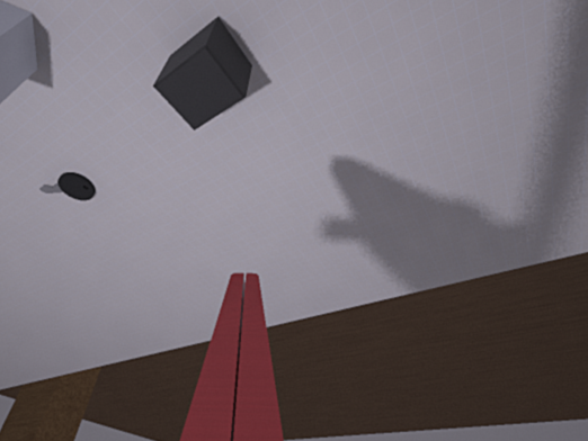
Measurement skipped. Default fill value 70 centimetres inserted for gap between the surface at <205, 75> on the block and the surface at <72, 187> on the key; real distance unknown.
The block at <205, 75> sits 17.5 centimetres from the camera.
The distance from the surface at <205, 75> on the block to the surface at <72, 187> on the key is 17.1 centimetres.
